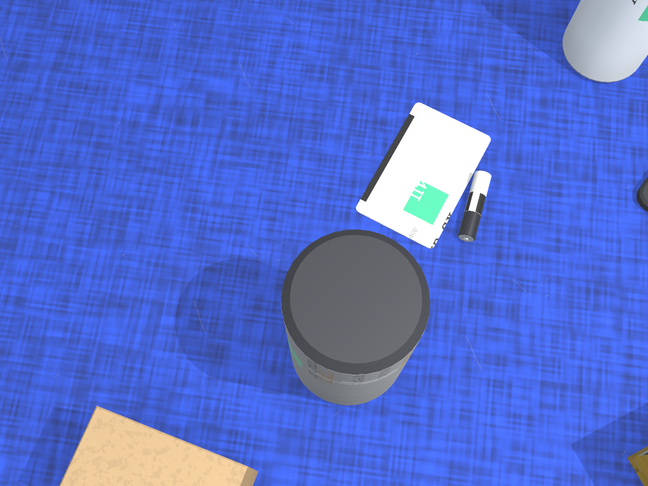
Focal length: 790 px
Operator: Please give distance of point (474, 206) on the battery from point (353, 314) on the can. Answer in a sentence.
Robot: They're about 16.5 centimetres apart.
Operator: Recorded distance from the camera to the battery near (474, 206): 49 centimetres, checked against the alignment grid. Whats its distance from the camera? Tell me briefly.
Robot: According to the information above, 49 centimetres.
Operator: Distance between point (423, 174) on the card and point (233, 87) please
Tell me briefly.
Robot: 13.9 centimetres
